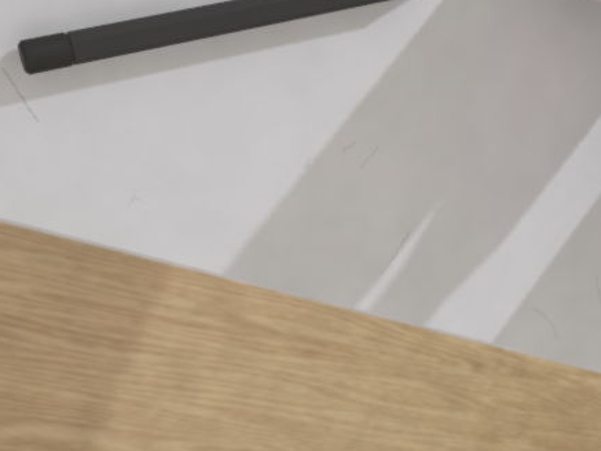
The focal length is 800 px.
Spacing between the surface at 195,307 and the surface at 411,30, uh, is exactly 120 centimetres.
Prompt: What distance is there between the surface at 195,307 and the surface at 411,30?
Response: 120 centimetres.

